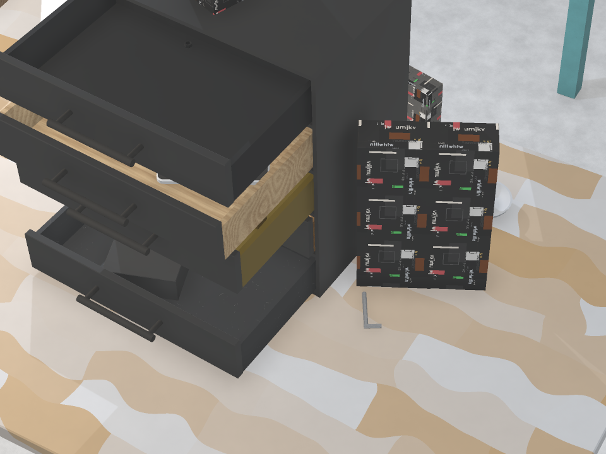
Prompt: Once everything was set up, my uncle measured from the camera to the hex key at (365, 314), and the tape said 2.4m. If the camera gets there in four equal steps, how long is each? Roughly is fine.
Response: 0.6m.

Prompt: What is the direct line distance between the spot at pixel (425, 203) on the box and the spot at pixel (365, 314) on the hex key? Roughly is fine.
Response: 0.2m.

